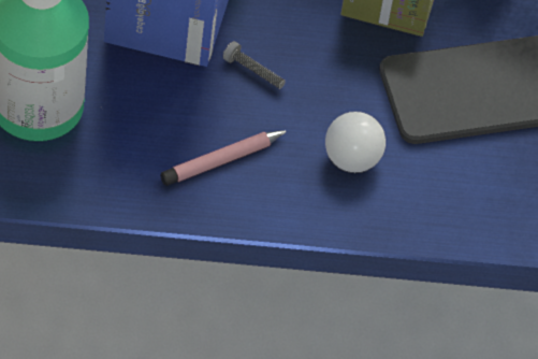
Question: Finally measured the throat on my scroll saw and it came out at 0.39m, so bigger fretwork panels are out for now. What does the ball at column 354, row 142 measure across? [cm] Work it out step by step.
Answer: Depth ≈ 199.4 cm
Opposite edges: (325, 141), (384, 141)
Apparent size = 384 - 325 = 59 px
Focal length ≈ 2820 px
True size = depth × apparent size / focal length = 199.4 × 59 / 2820 = 4.2 cm
